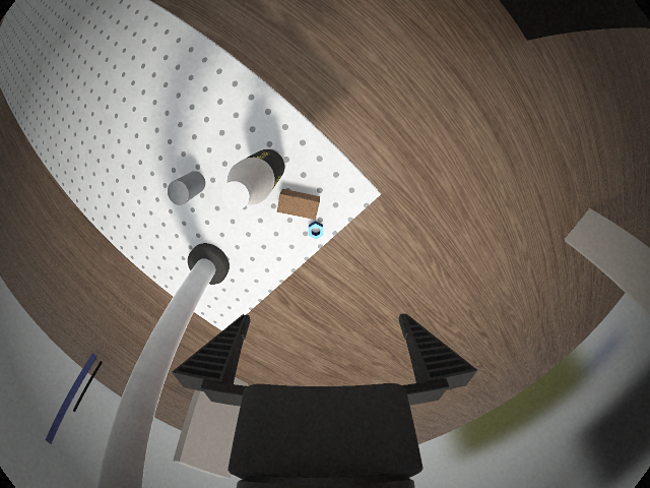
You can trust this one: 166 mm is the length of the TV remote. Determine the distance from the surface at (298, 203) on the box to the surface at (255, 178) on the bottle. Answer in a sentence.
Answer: The distance is about 136 mm.
